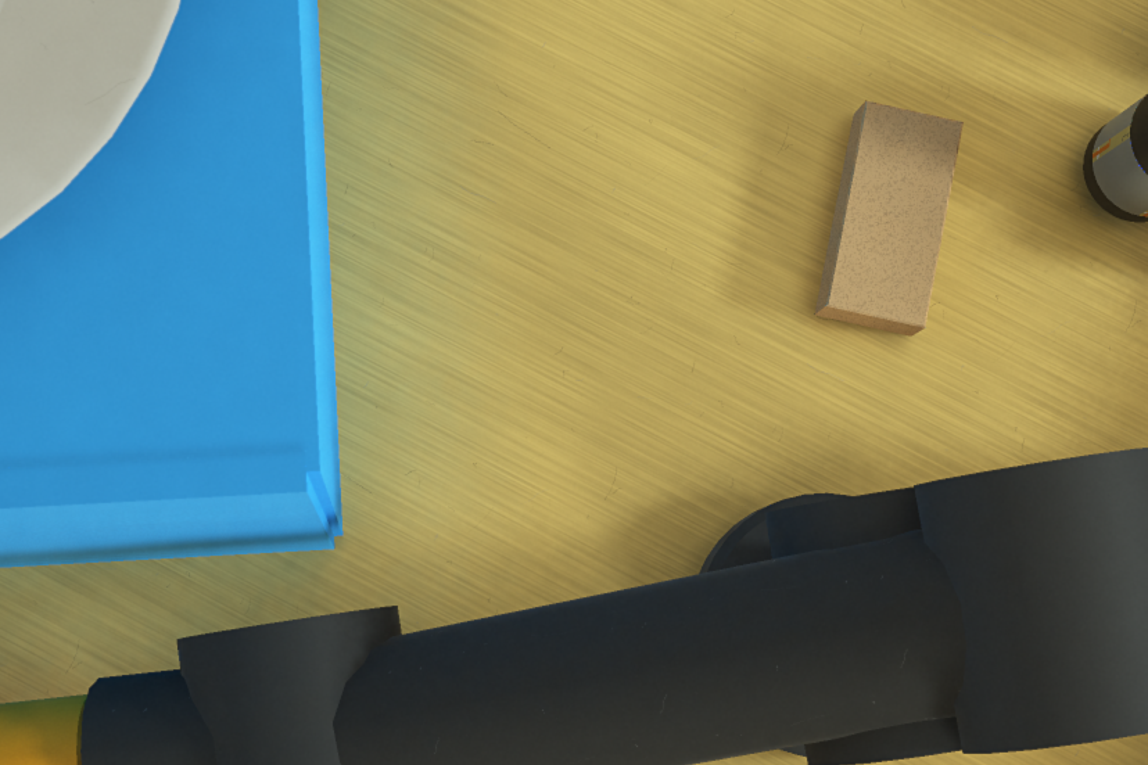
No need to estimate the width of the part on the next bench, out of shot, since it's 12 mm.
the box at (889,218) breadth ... 43 mm
